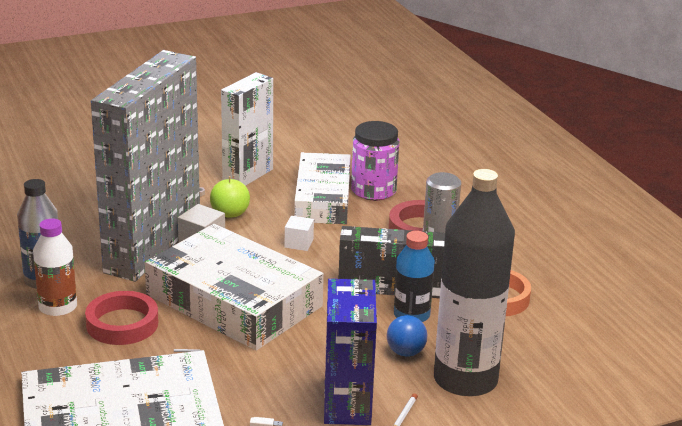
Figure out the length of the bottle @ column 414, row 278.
12 centimeters
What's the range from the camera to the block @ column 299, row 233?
203 centimeters
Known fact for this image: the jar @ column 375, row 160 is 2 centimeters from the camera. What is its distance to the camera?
I think there's been a mix-up: it looks like 215 centimeters, not 2 centimeters.
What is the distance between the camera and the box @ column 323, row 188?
214 centimeters
